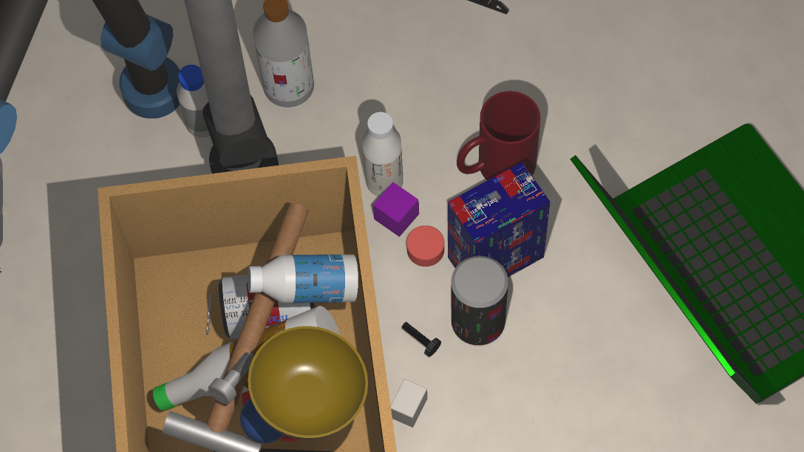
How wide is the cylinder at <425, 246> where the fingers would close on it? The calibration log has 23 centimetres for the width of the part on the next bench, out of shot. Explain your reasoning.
Distance from the camera ≈ 214.1 cm
Edges: (406, 245), (443, 245)
Size in the image = 443 − 406 = 37 px
Focal length ≈ 1740 px
Real size = distance from the camera × size in the image / focal length = 214.1 × 37 / 1740 = 4.6 cm
